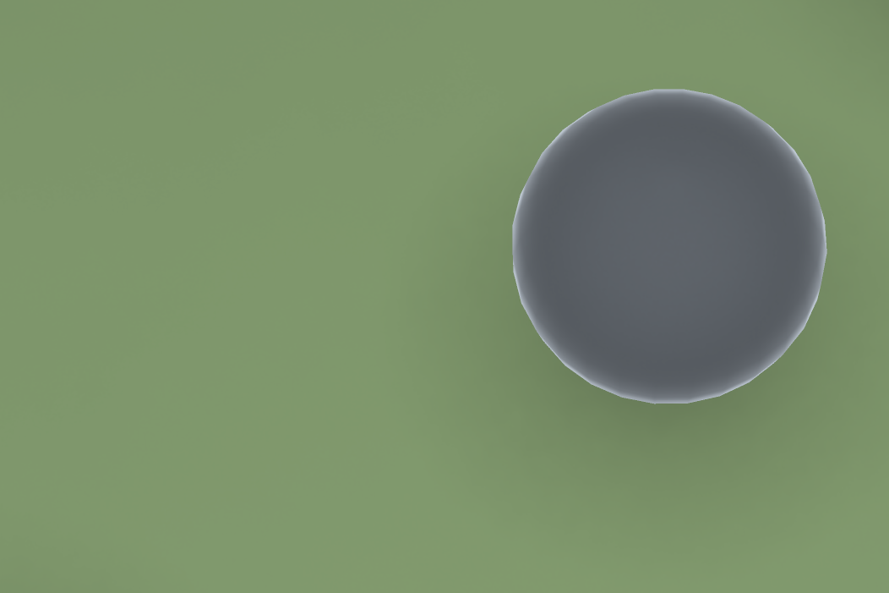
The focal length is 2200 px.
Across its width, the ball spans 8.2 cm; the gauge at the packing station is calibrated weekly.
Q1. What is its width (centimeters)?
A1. 8.2

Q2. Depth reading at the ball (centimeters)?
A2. 55

